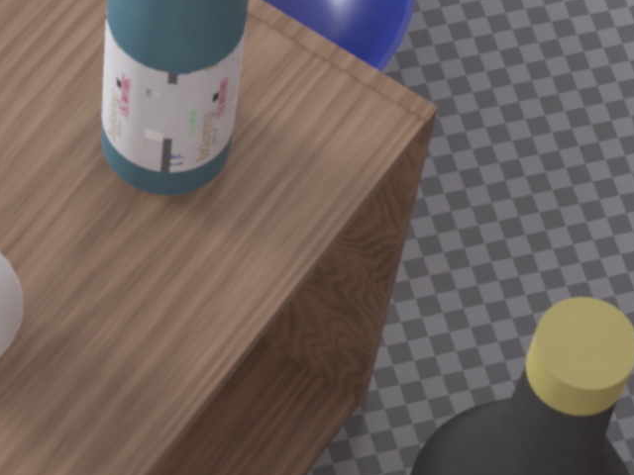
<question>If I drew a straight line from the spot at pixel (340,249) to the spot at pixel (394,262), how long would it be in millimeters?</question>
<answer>24 millimetres</answer>
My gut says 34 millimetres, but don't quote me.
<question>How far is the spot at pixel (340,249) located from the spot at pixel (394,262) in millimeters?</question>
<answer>24 millimetres</answer>
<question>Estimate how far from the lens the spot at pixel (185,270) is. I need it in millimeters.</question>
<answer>863 millimetres</answer>
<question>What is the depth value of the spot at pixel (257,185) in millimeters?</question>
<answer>881 millimetres</answer>
